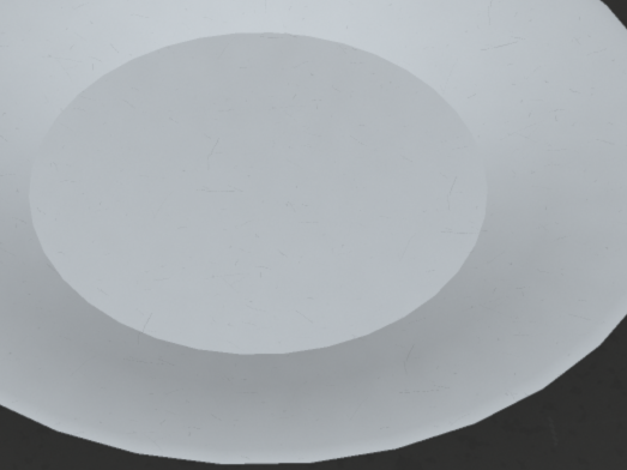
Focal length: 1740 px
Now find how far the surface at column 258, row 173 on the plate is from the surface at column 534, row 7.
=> ~7.3 cm
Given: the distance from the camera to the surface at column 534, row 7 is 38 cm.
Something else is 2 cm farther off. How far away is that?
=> 40 cm
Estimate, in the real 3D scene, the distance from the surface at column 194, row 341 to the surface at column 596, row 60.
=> ~10.7 cm
